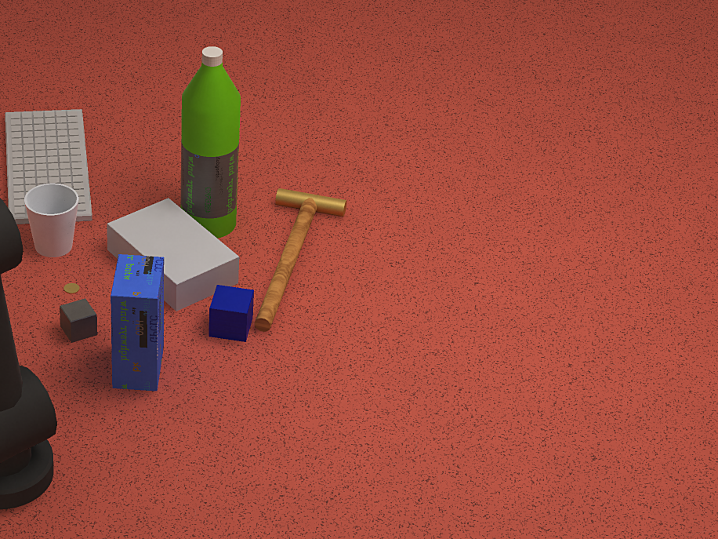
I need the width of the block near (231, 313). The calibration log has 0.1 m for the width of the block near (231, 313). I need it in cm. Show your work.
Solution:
Real size = 10.0 cm (given)
There's nothing to calculate: the width is 10.0 cm.
